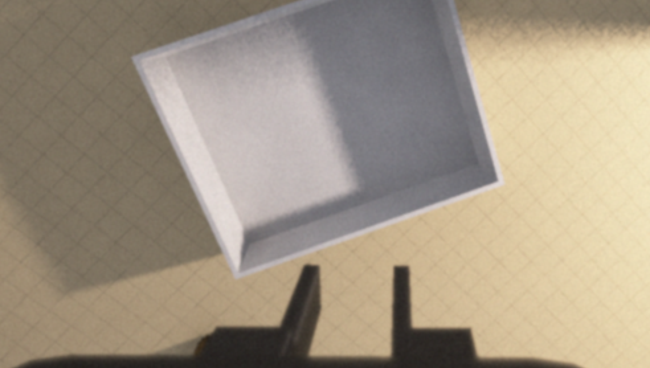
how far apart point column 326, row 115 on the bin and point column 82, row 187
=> about 0.197 meters
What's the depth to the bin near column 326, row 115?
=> about 0.422 meters
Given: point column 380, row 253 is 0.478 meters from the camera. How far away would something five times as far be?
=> 2.39 meters
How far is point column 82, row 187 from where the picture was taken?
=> about 0.464 meters
